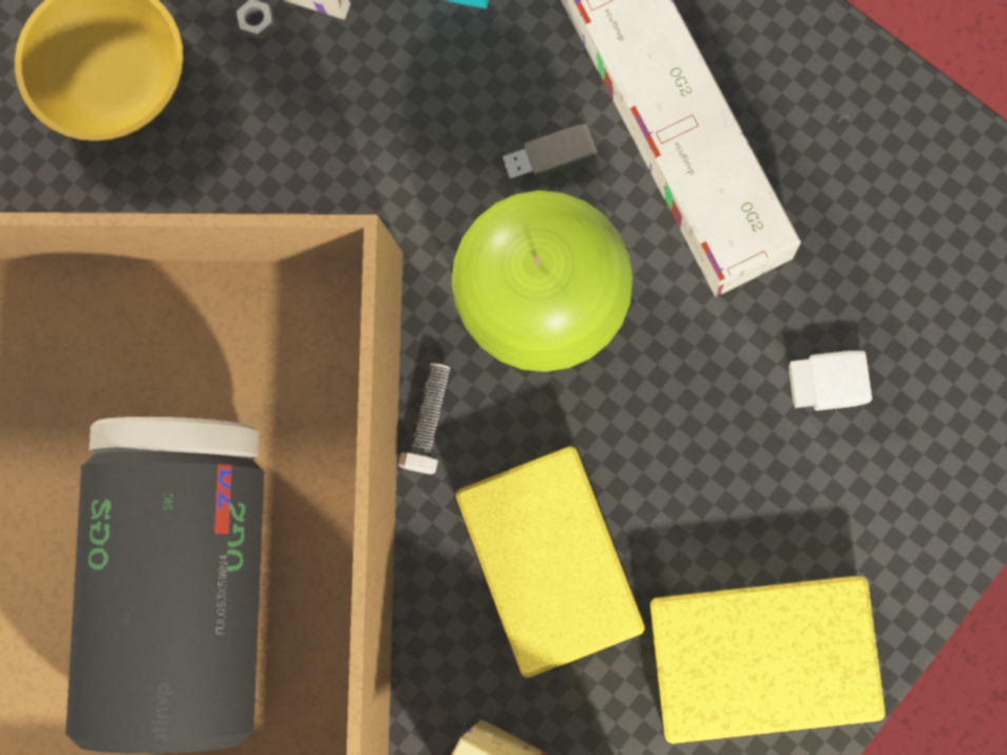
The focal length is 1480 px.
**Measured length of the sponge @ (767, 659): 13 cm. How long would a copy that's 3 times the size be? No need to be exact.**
39 cm

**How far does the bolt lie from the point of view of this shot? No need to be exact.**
Roughly 92 cm

